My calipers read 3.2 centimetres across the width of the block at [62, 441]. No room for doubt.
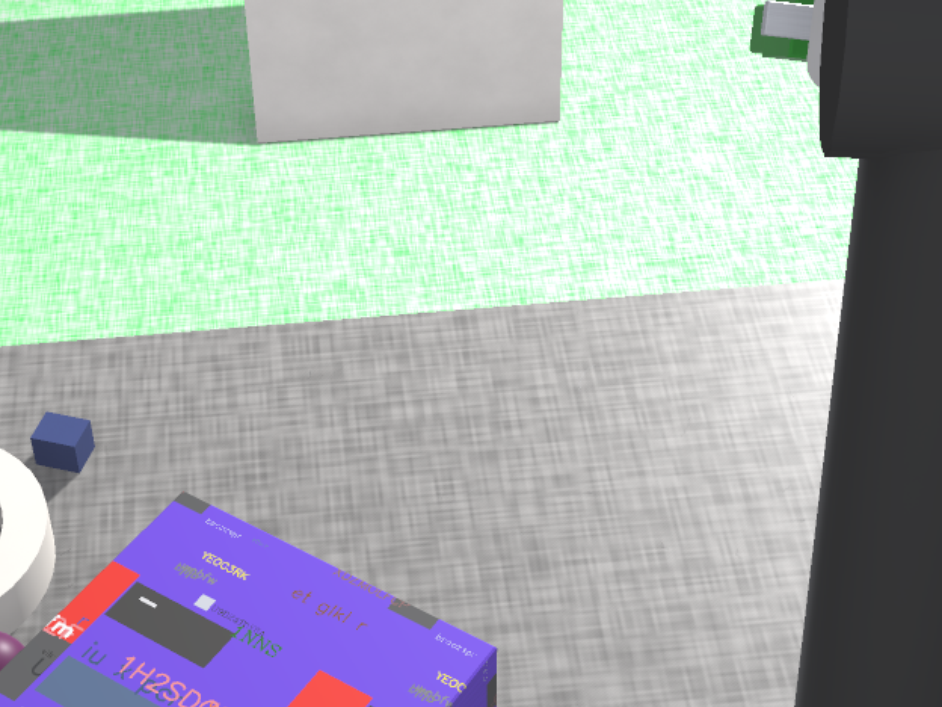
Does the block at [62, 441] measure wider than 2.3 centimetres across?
yes
